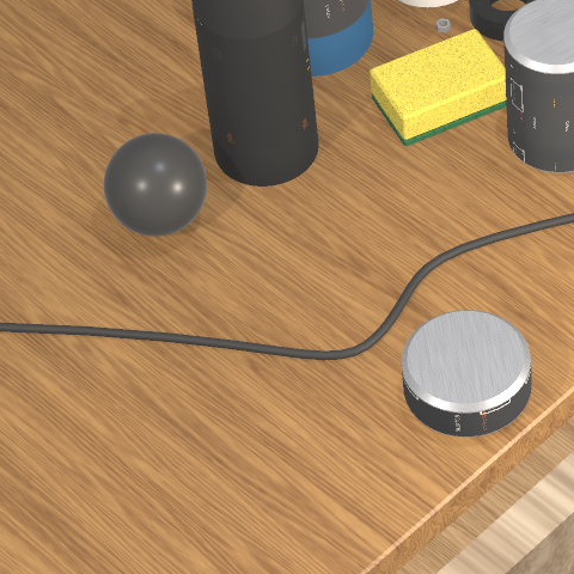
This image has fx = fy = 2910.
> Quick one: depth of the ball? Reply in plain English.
Approximately 199cm.
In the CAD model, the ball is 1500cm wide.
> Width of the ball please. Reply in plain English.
1500cm can't be right. It looks like about 7cm.
